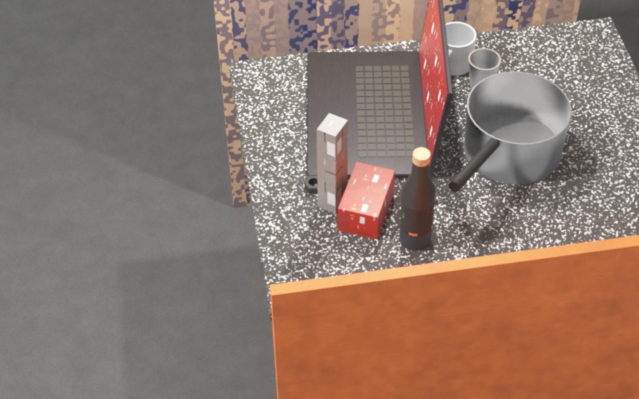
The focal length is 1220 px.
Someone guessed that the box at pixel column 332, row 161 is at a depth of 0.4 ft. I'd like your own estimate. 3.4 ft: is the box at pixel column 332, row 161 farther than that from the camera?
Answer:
Yep.
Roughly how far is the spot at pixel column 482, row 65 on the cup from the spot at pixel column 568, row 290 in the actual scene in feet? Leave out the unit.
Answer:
2.3
